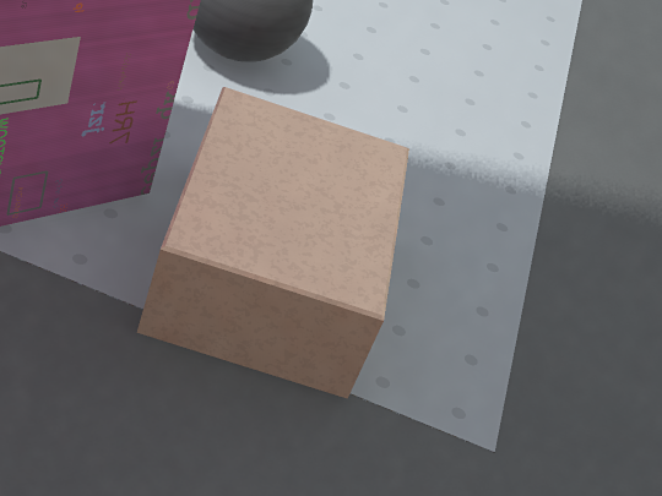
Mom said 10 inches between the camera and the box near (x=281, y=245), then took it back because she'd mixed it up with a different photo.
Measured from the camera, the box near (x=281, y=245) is 11 inches away.
